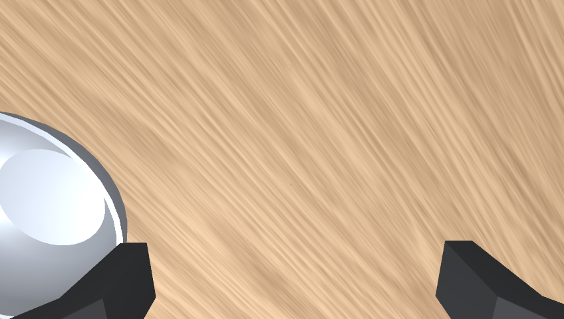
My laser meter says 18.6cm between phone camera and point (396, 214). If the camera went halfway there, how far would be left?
It works out to 9.3cm.

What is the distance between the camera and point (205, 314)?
Depth: 21cm.

